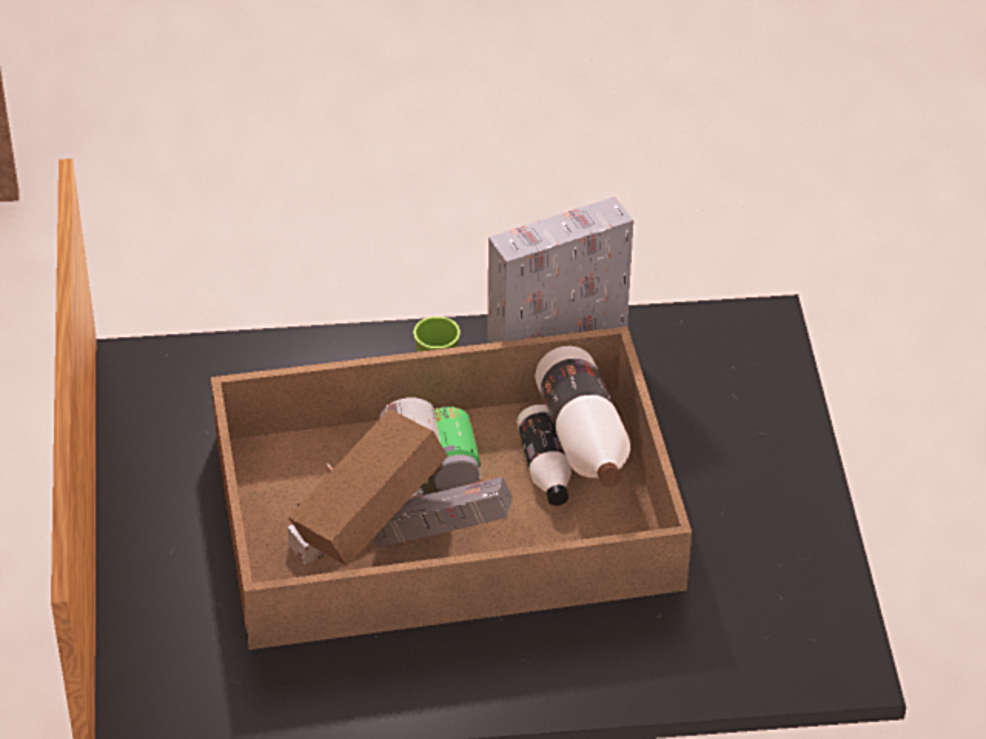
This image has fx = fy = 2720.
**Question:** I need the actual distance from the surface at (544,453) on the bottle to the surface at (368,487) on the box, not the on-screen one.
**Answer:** It comes to 0.31 m.

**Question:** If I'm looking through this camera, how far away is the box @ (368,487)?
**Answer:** The depth is 3.63 m.

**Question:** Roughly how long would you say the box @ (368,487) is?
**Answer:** Around 0.22 m long.

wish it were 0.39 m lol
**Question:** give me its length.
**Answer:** That's around 0.22 m.

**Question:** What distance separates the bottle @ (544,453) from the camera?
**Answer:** The depth is 3.82 m.

